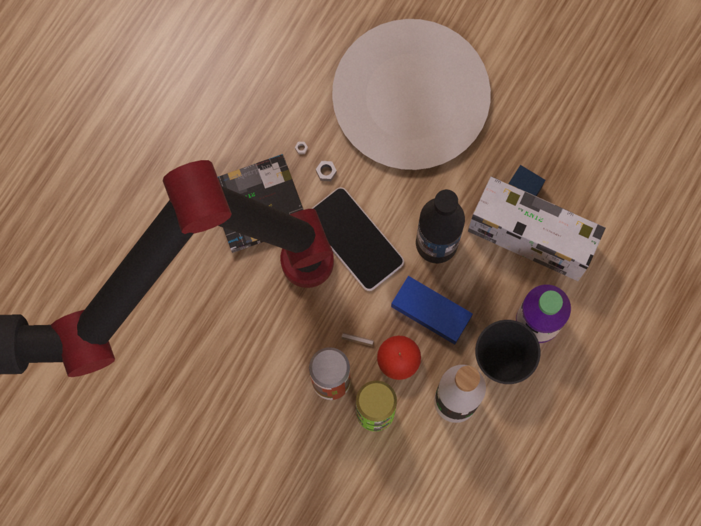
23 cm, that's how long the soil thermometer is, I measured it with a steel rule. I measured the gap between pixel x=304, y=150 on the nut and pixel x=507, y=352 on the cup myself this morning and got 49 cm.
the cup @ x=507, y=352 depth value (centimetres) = 247
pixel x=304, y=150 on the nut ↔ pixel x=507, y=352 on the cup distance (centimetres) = 49
